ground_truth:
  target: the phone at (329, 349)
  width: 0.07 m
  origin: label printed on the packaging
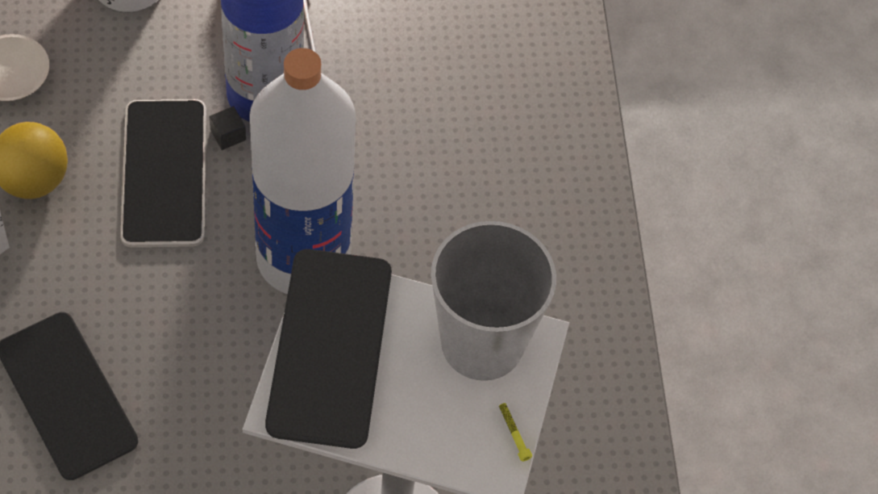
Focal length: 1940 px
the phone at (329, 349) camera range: 1.35 m
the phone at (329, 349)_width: 0.07 m
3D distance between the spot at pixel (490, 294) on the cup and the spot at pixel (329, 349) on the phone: 0.12 m
